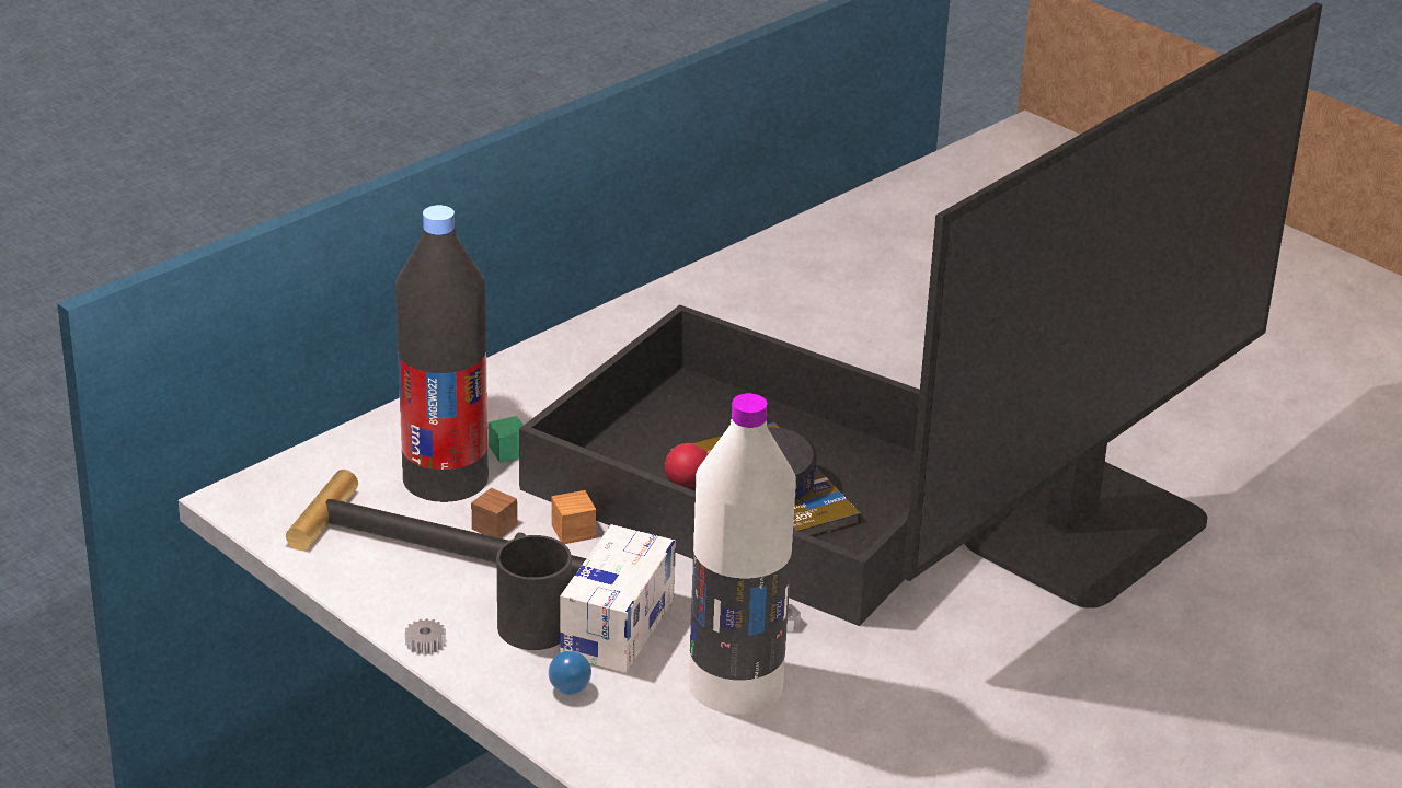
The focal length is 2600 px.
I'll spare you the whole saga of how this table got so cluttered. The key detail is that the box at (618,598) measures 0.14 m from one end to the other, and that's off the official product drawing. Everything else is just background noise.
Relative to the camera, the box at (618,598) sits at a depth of 2.44 m.
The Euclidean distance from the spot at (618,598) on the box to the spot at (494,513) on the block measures 0.23 m.
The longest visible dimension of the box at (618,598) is 0.14 m.
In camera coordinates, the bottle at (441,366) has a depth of 2.6 m.
